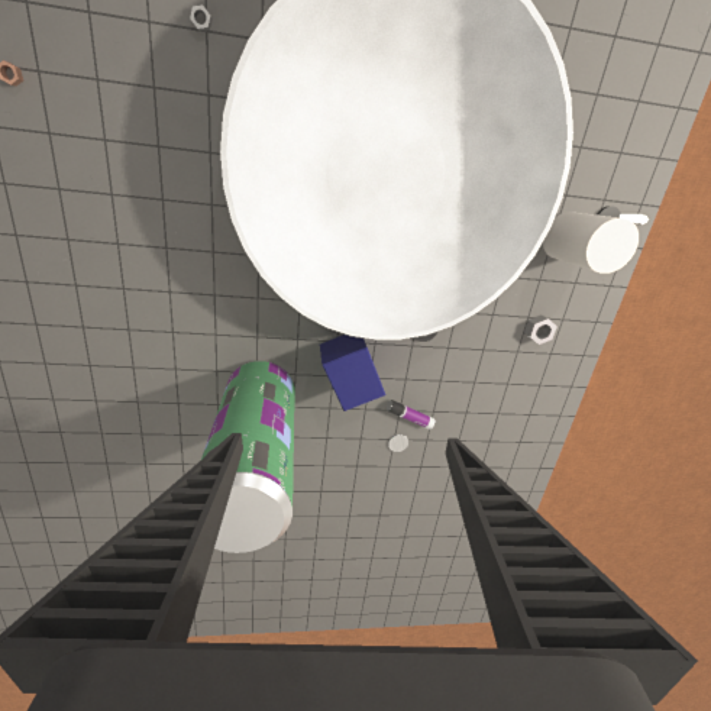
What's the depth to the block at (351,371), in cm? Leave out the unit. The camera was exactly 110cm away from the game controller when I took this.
27.3
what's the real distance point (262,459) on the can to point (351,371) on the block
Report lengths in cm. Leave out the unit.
9.7
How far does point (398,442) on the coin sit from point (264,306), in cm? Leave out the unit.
16.9
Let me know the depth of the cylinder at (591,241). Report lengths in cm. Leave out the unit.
24.6
